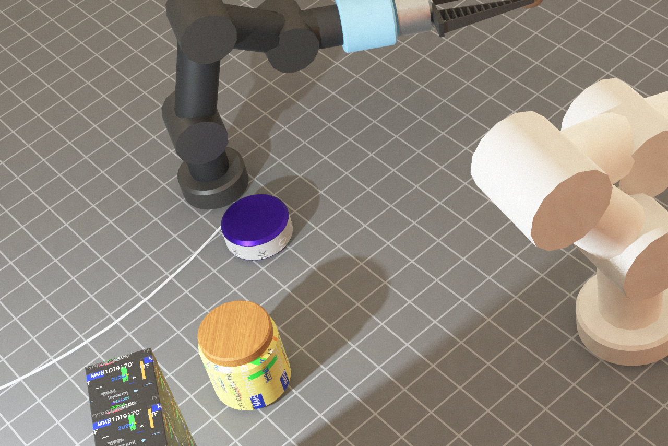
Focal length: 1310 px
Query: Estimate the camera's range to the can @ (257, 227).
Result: Depth: 1.59 m.
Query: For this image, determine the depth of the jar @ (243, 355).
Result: Its depth is about 1.38 m.
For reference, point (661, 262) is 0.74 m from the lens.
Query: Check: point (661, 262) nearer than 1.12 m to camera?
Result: yes
